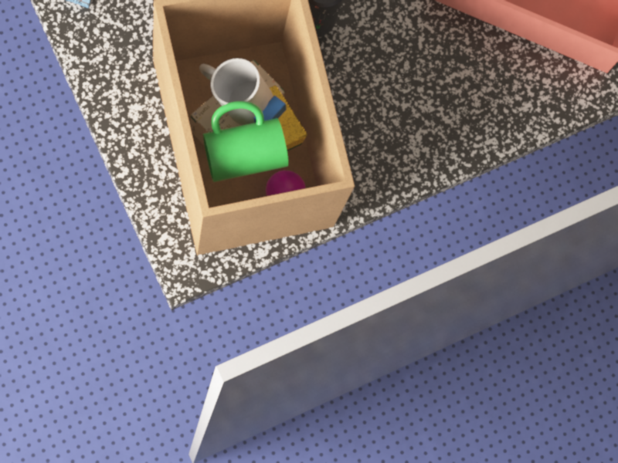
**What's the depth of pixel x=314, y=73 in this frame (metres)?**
Approximately 1.91 metres

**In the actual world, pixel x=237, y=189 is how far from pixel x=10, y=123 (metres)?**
Approximately 1.05 metres

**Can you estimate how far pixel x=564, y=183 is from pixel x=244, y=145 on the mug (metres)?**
Approximately 1.34 metres

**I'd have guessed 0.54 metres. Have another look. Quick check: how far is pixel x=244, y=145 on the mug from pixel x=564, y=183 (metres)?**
Approximately 1.34 metres

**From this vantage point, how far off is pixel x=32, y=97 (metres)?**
Approximately 2.97 metres

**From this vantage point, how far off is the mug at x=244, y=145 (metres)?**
Approximately 1.87 metres

